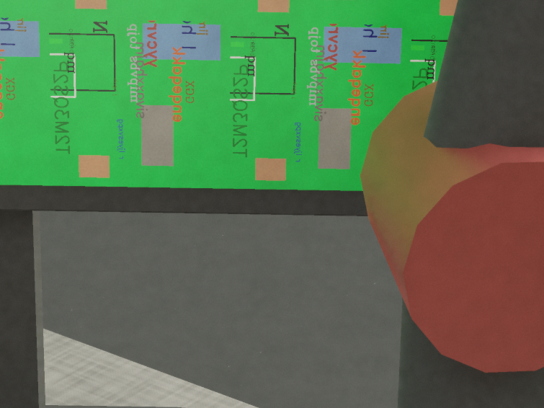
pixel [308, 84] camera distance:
83.4 centimetres
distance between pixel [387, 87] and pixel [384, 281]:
179.5 centimetres
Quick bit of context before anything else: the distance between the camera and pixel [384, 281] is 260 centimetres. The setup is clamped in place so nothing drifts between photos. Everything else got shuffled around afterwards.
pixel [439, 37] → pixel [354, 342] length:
164 centimetres
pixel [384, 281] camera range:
260 centimetres
